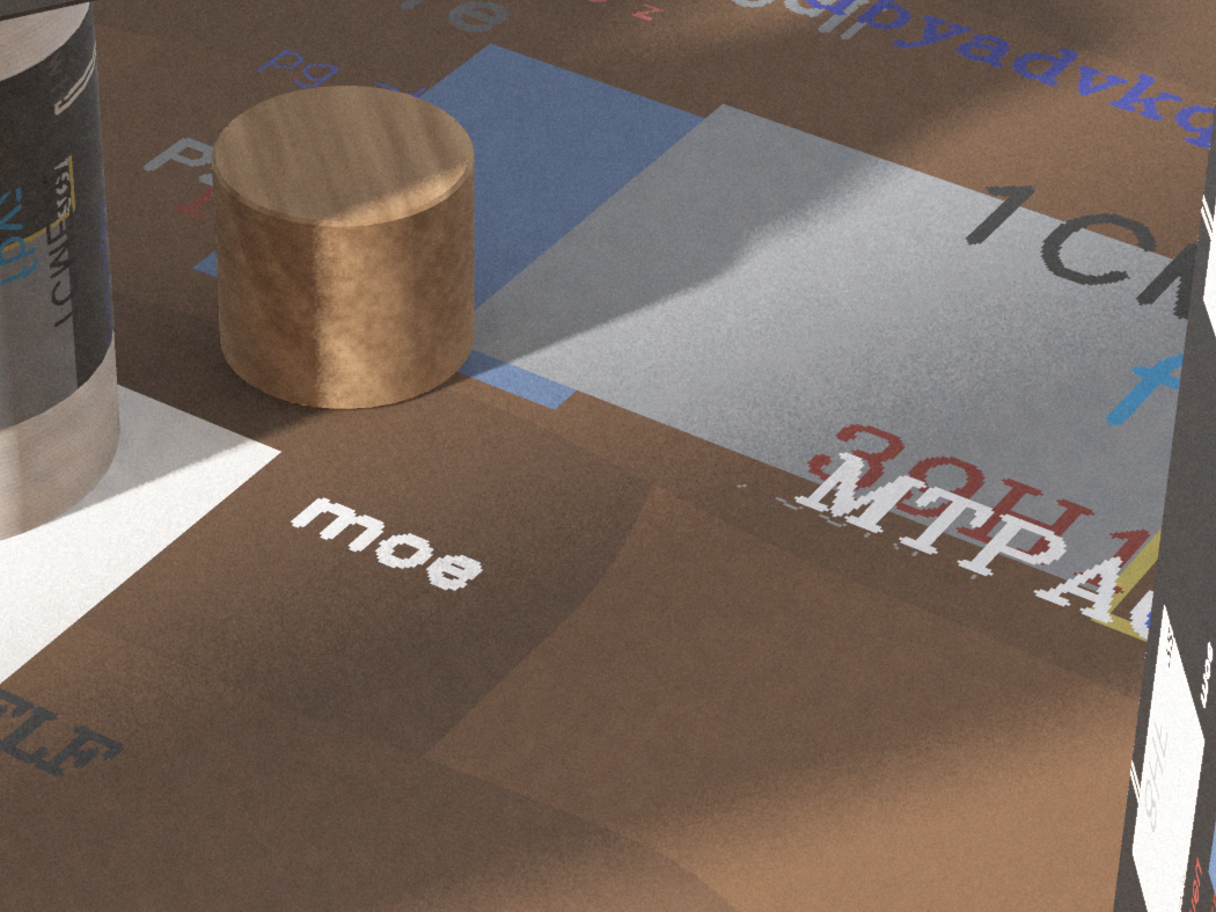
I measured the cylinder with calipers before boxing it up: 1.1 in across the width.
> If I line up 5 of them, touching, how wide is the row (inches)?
5.5 in
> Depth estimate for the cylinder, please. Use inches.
16.8 in
